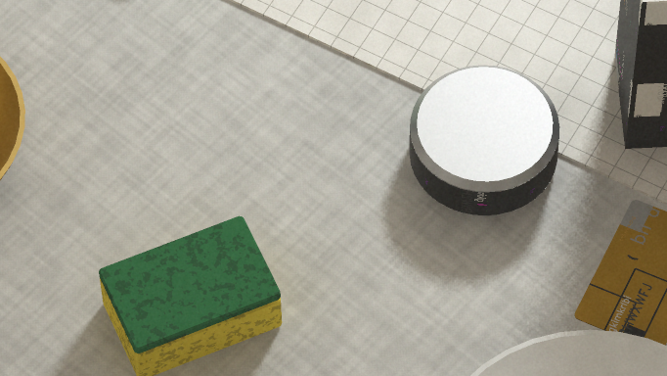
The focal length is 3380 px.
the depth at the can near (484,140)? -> ~190 cm
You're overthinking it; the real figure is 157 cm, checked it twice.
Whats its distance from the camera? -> 157 cm
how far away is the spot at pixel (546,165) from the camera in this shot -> ~157 cm
